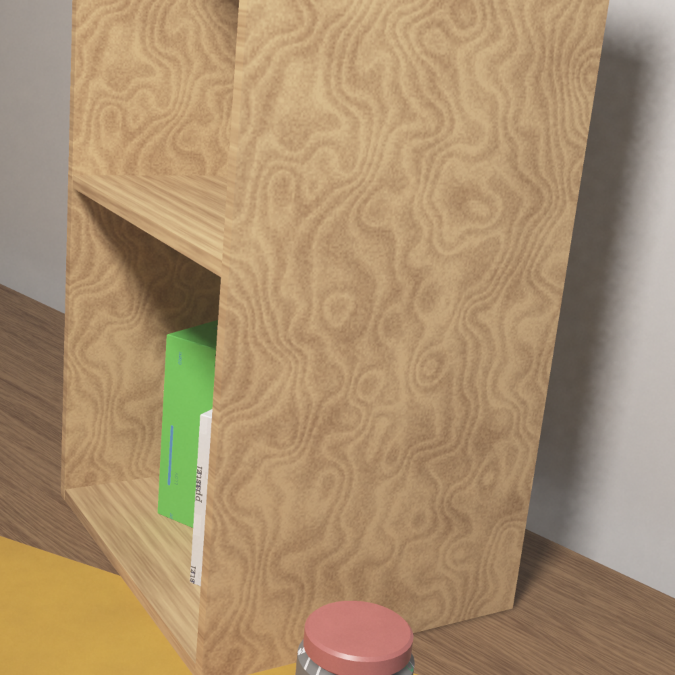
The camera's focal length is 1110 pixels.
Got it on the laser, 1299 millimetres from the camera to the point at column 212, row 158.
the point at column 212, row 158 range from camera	1299 millimetres
